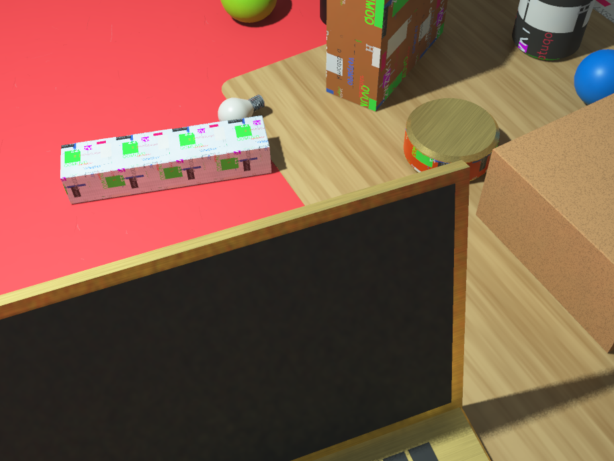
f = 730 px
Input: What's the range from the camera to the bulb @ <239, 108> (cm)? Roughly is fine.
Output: Its depth is about 70 centimetres.
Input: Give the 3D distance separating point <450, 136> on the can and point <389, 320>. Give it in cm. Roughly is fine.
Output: Estimated: 27 centimetres.
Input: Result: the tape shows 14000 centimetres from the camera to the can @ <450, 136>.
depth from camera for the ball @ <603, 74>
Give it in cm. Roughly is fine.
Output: Roughly 69 centimetres.
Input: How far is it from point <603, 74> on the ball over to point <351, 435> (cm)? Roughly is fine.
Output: approx 43 centimetres
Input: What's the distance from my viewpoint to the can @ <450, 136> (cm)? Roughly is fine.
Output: Roughly 66 centimetres. The 14000 centimetres figure must have the wrong number or unit.
